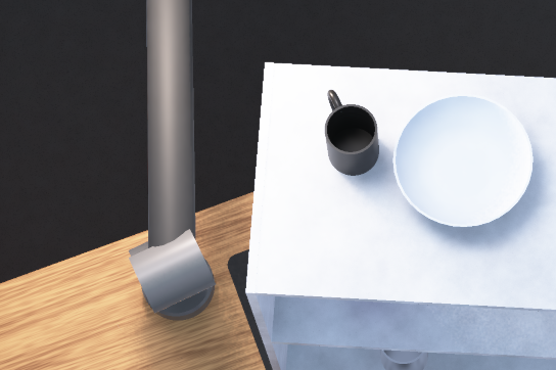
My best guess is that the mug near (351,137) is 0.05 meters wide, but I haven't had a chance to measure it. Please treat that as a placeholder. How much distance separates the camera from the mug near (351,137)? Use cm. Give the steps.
True span ≈ 6.5 cm
Opposite edges: (325, 133), (377, 129)
Span in the image = √((377 - 325)² + (133 - 129)²) = 52 px
Focal length ≈ 2080 px
Distance from the camera = focal length · true span / span in the image = 2080 · 6.5 / 52 = 260.0 cm
